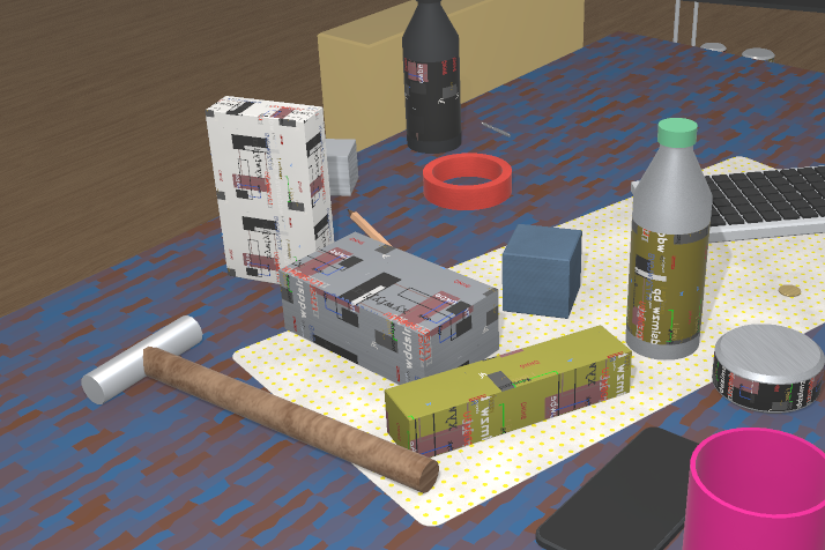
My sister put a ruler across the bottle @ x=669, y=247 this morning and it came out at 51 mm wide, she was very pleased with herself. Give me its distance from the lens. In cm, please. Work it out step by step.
Real size = 5.1 cm (given)
Edge pixels: (631, 236), (707, 241)
Size in pixels = √((707 − 631)² + (241 − 236)²) = 76 px
Focal length ≈ 1190 px
Depth = focal length × real size ÷ size in pixels = 1190 × 5.1 ÷ 76 = 79.9 cm
